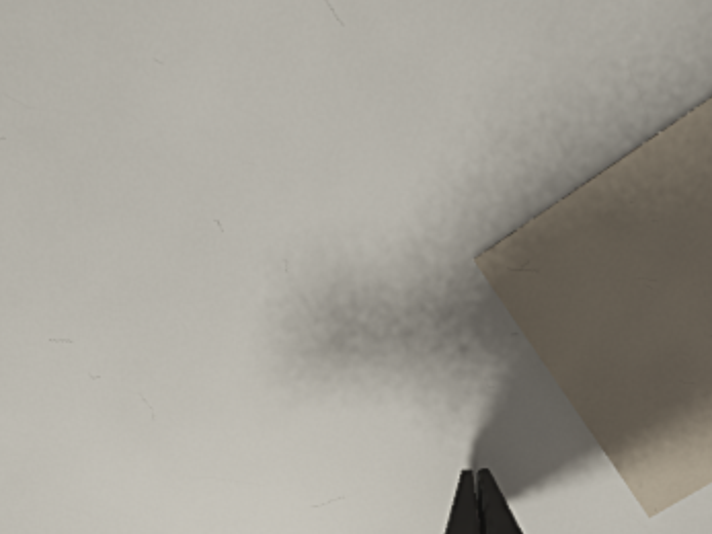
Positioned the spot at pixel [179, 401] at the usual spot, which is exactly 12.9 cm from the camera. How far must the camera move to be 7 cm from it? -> 5.9 cm
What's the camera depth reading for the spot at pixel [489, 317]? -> About 11.9 cm
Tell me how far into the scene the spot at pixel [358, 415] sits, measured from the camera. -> About 12.5 cm
